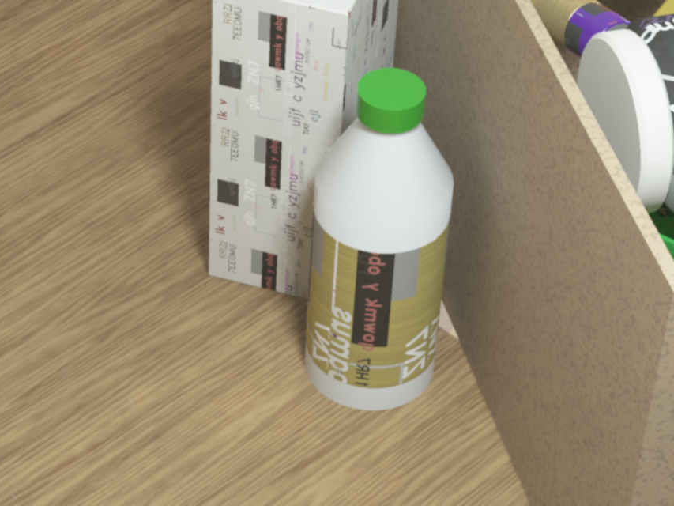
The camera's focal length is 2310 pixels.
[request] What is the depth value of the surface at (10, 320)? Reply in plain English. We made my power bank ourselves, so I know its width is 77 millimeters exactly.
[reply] 1136 millimeters or so.
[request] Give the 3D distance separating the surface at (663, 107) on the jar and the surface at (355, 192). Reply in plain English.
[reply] Roughly 148 millimeters in a straight line.
